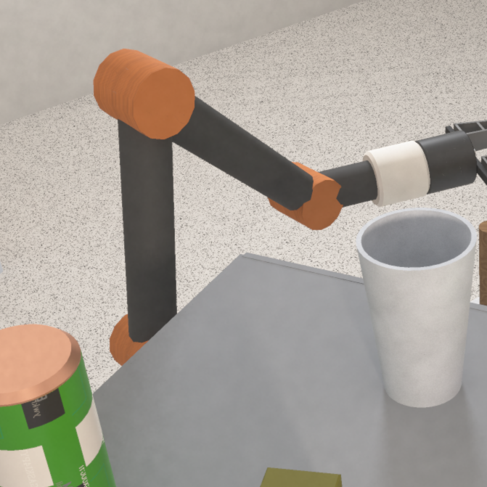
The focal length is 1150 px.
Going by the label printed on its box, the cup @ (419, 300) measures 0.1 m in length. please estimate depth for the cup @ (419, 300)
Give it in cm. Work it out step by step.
Physical size = 10.0 cm, as given
Edges: (399, 402), (419, 207)
Size in the image = sqrt((419 - 399)**2 + (402 - 207)**2) = 196 px
Distance = focal length * physical size / size in the image = 1150 * 10.0 / 196 = 58.7 cm
